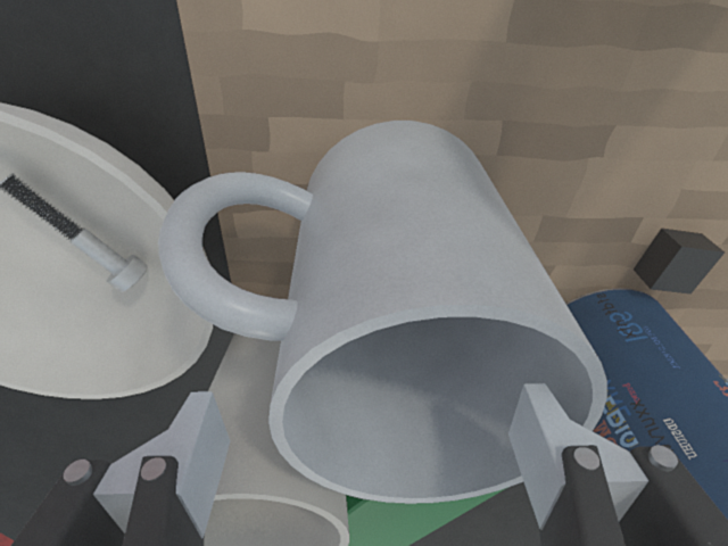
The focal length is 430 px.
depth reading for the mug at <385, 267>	88 mm
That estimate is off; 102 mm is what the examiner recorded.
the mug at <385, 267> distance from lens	102 mm
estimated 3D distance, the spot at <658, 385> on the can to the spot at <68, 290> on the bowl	290 mm
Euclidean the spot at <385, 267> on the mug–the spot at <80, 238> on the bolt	160 mm
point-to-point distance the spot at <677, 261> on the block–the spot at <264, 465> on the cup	212 mm
